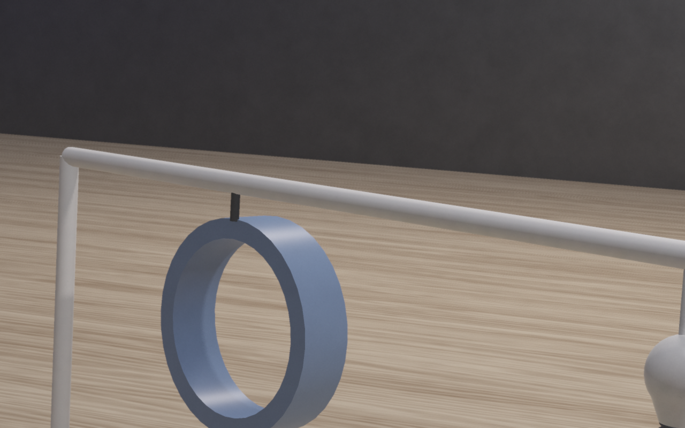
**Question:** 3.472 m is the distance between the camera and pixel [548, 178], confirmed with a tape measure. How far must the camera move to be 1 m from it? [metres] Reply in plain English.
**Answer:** Going by the figure you gave, it's 2.472 m.

